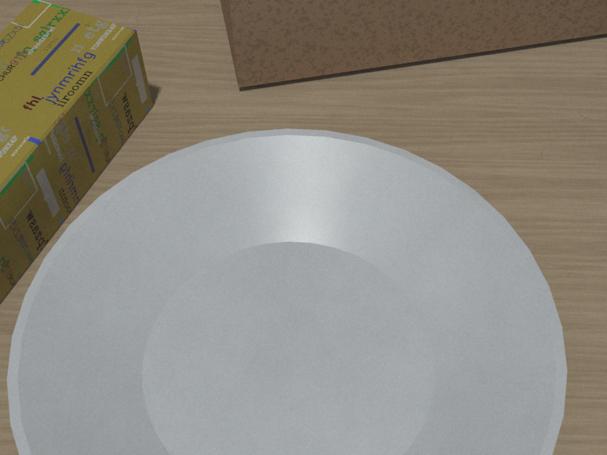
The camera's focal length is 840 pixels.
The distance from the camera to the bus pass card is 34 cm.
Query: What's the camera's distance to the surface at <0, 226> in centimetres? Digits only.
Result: 26.6
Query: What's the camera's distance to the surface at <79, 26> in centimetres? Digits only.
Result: 30.3
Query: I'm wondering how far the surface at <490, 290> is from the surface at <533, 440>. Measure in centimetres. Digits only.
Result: 5.2
